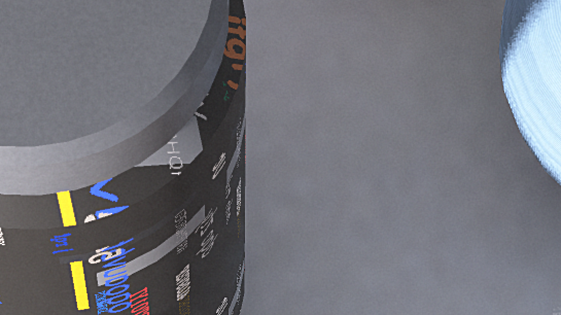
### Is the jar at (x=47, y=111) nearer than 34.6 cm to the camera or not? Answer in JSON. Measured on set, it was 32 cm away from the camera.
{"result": true}

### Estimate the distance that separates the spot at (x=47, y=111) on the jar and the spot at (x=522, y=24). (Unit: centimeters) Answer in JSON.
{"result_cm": 10.8}

